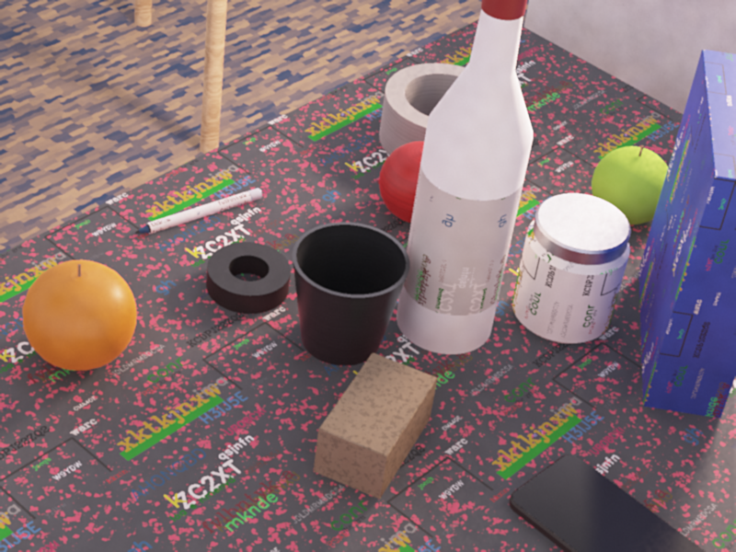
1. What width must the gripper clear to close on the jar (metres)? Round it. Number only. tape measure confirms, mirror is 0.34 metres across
0.08
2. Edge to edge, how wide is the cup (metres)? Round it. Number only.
0.08
